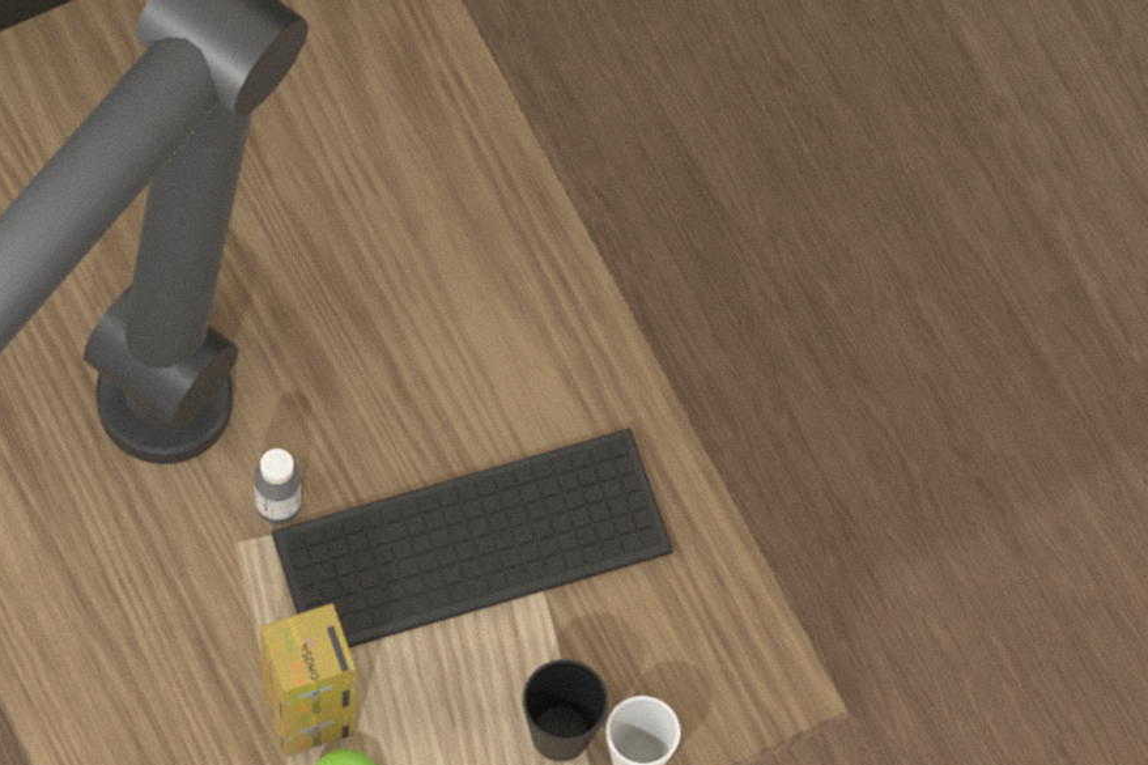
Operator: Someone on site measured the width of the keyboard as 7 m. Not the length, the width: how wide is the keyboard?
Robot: I think there's been a mix-up: it looks like 0.13 m, not 7 m.
